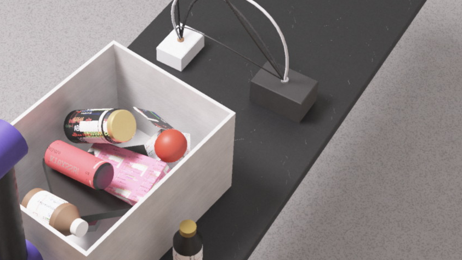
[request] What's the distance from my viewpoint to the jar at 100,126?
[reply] about 1.82 m
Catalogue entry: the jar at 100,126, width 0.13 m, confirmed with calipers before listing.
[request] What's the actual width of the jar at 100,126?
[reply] 0.13 m
